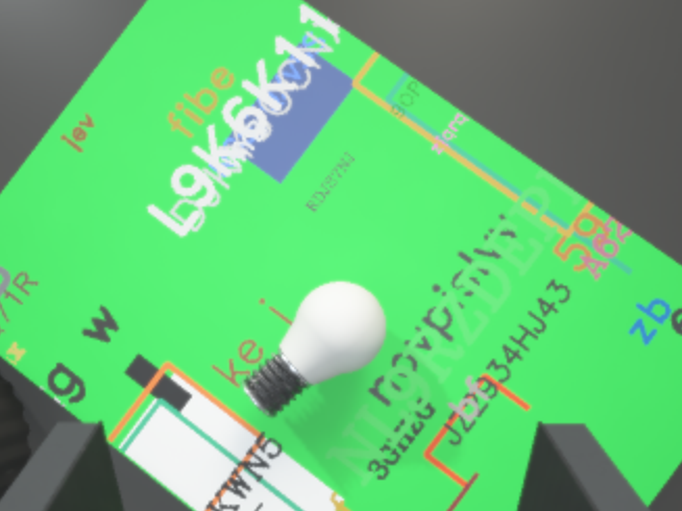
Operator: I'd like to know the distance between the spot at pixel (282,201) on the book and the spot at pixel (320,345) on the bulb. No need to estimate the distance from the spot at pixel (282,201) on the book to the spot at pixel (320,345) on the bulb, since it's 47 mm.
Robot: 47 mm.
